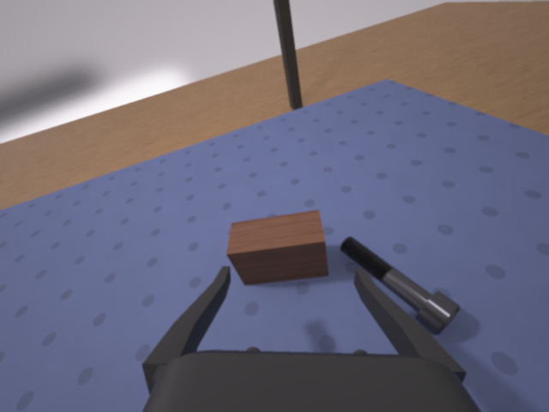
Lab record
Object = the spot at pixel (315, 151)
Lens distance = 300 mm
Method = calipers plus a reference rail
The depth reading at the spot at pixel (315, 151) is 300 mm.
